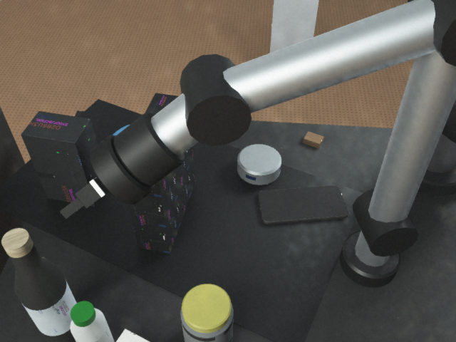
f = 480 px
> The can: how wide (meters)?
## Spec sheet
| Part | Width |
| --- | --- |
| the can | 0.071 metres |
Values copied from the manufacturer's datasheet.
0.071 metres wide.
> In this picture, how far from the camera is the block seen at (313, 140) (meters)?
0.847 metres.
